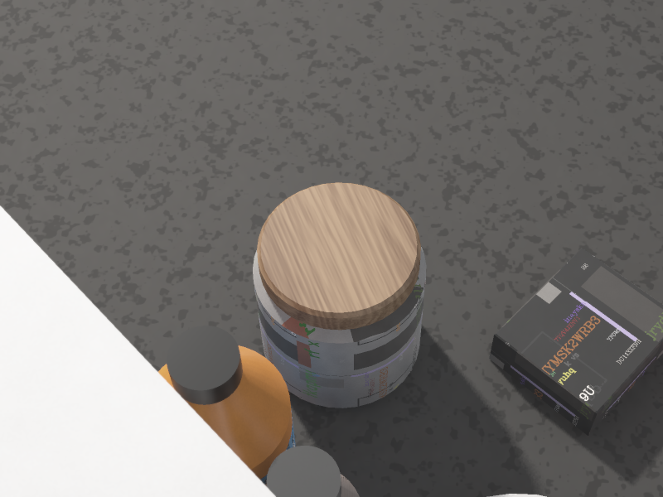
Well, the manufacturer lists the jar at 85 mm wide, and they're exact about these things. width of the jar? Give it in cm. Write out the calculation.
Actual span ≈ 8.5 cm (as stated)
There's nothing to calculate: the width is 8.5 cm.
